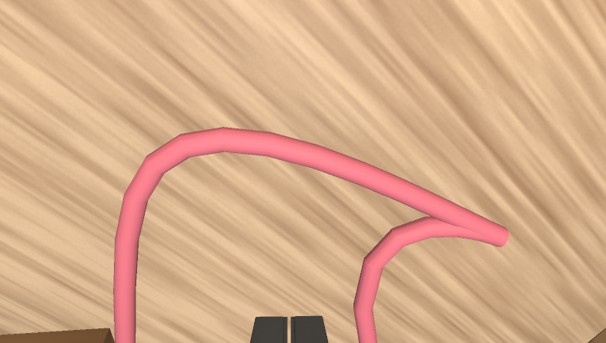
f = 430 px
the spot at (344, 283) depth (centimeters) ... 14.6
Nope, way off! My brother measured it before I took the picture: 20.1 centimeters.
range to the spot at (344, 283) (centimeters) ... 20.1
